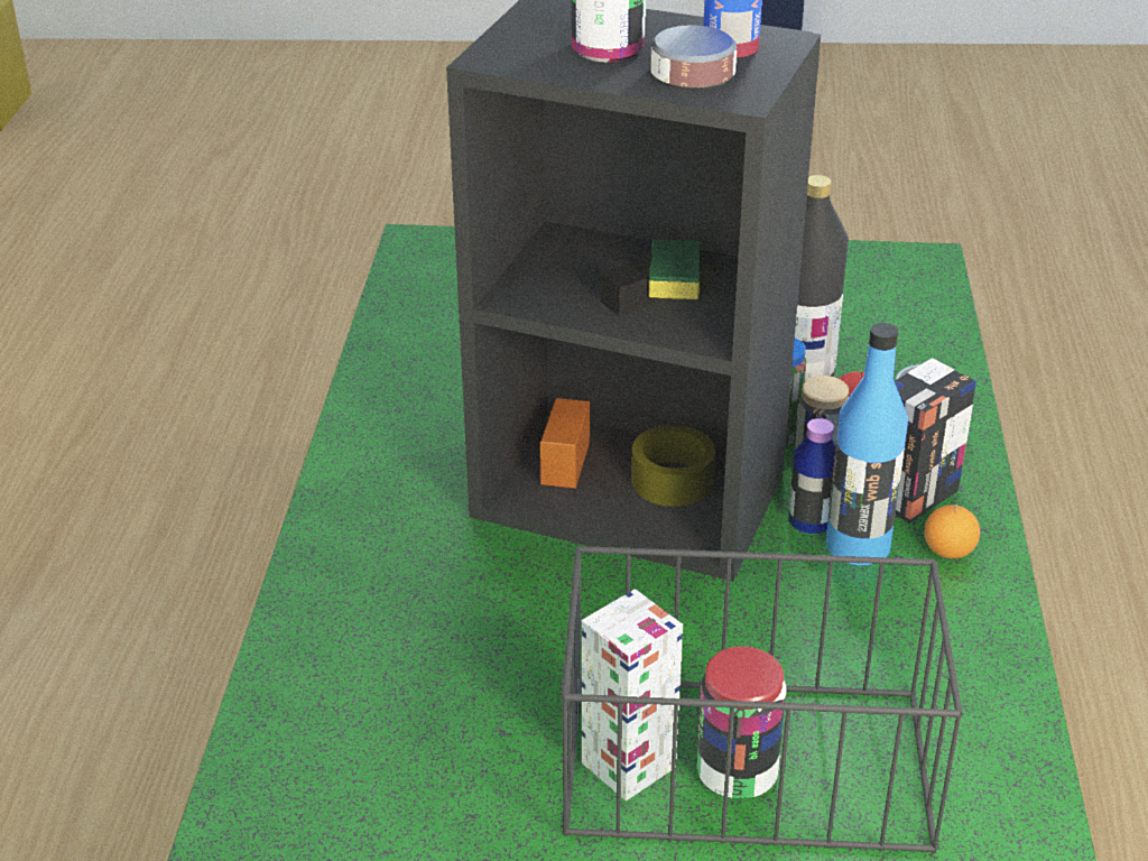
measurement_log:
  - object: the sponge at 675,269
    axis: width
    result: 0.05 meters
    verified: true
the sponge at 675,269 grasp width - 0.05 meters
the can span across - 0.08 meters
